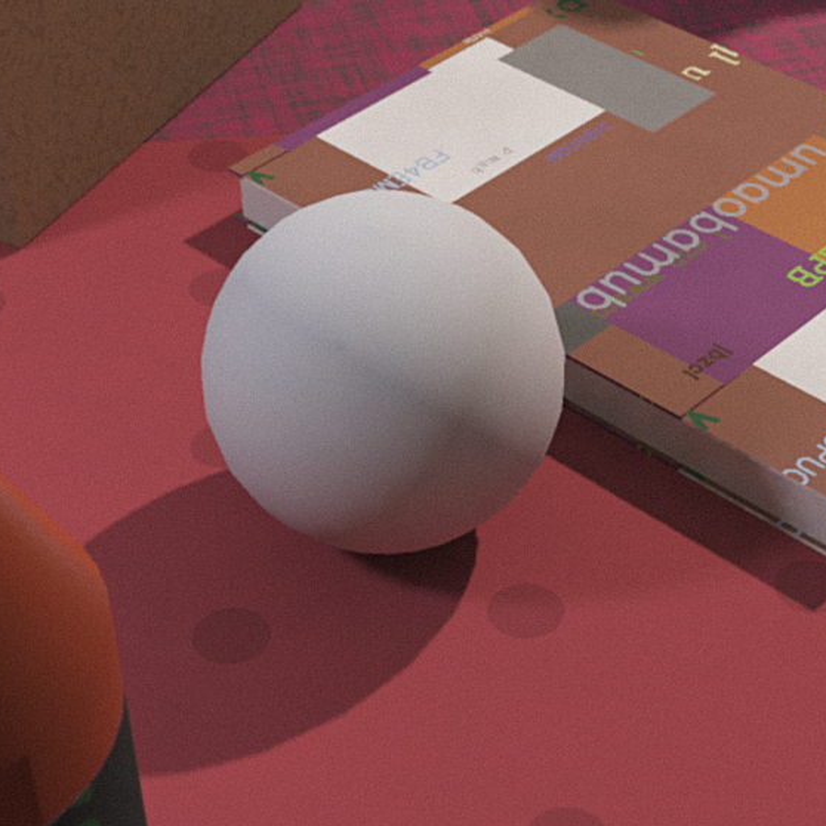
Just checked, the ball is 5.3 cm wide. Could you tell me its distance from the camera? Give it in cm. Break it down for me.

True size = 5.3 cm (your figure)
Edge pixels: (202, 371), (563, 371)
Size in pixels = 563 - 202 = 361 px
Focal length ≈ 2100 px
Depth = focal length · true size / size in pixels = 2100 · 5.3 / 361 = 30.8 cm
